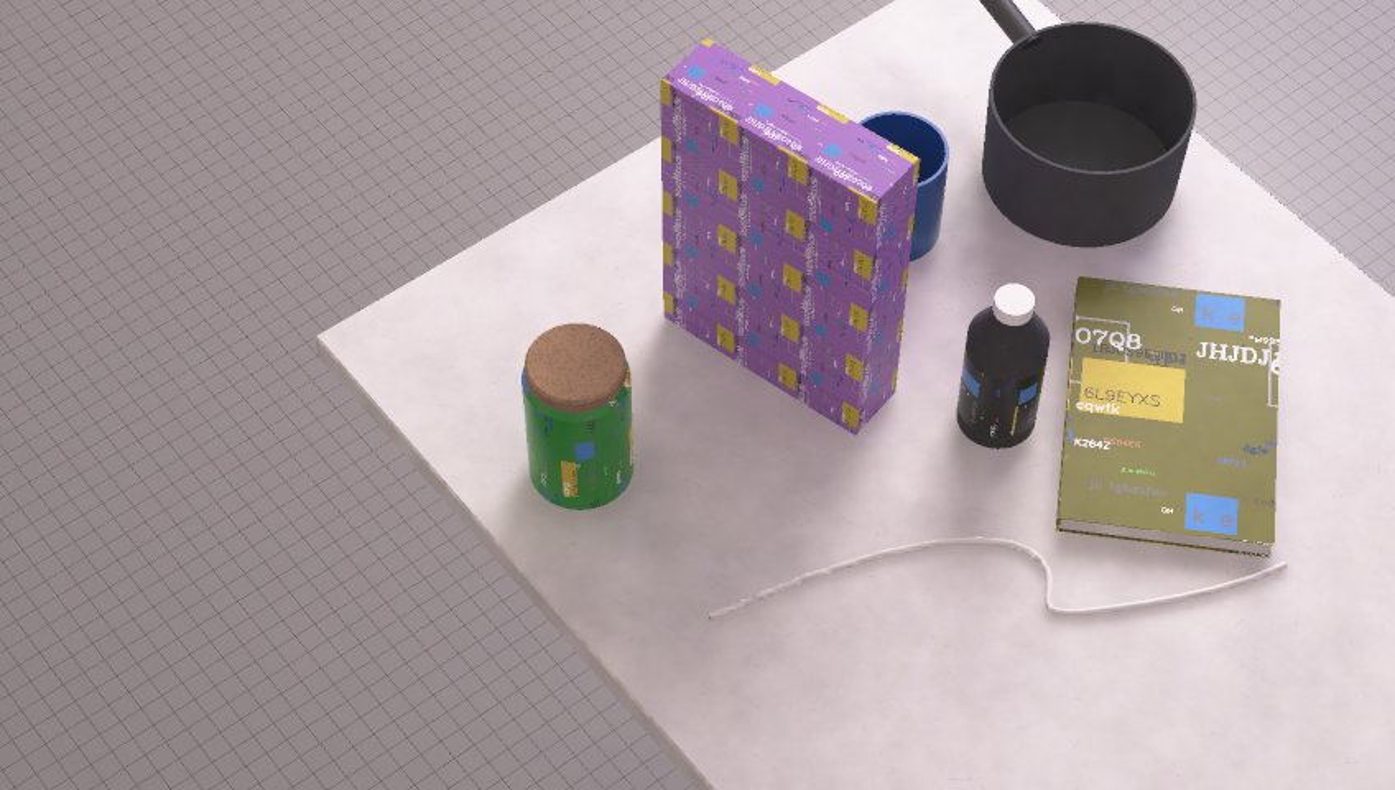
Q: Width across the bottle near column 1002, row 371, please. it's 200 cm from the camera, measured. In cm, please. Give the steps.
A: Distance from the camera ≈ 200.0 cm (your figure)
Edges: (964, 359), (1044, 372)
Size in pixels = √((1044 - 964)² + (372 - 359)²) = 81 px
Focal length ≈ 2610 px
Real size = distance from the camera × size in pixels / focal length = 200.0 × 81 / 2610 = 6.2 cm
